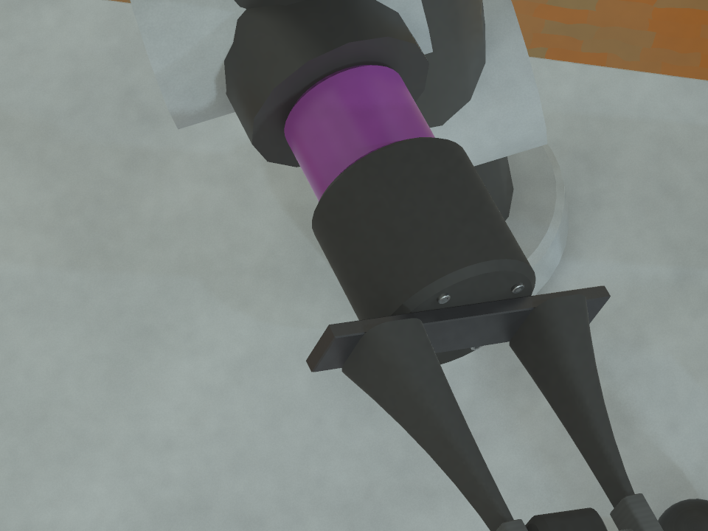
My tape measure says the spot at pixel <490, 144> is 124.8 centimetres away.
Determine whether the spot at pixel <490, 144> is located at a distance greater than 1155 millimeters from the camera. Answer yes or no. Yes.
